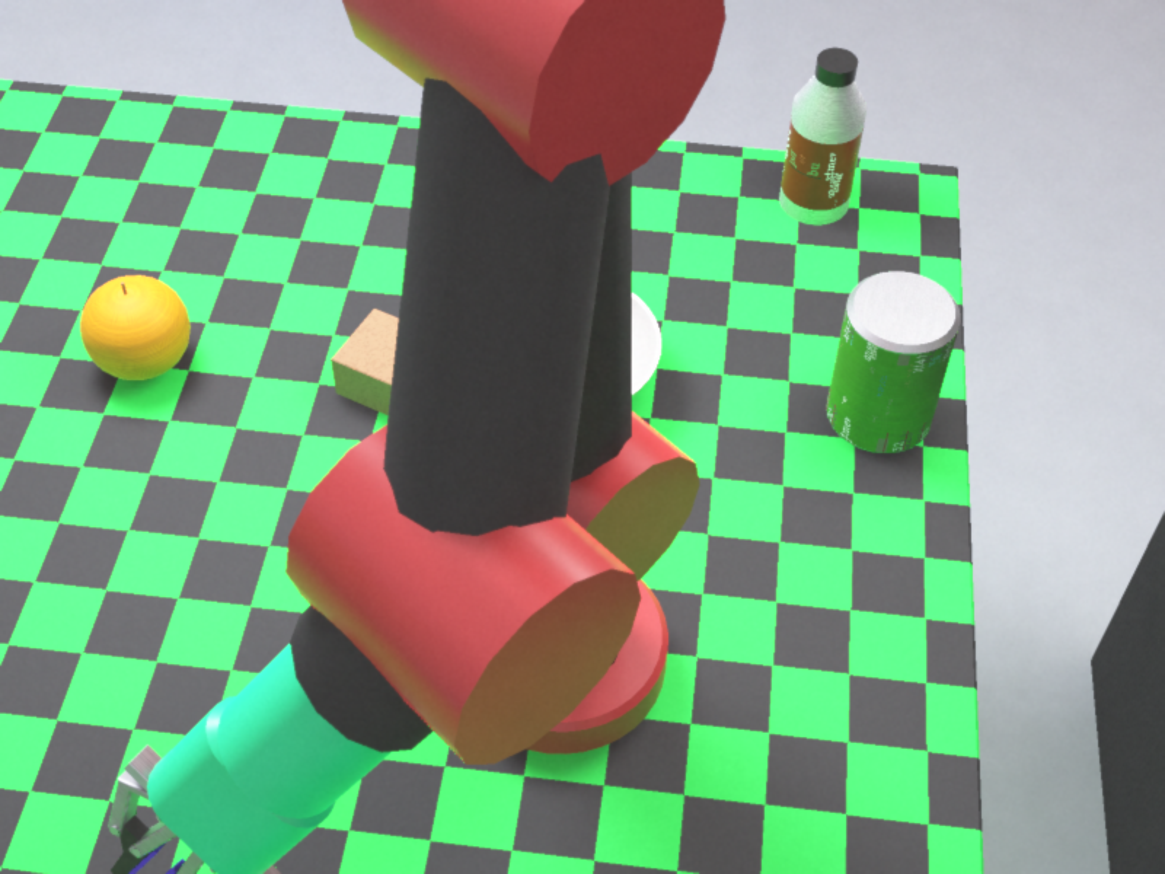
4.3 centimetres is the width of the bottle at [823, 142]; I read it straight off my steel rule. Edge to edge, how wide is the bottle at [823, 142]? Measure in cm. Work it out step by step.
Actual span = 4.3 cm (as stated)
There's nothing to calculate: the width is 4.3 cm.
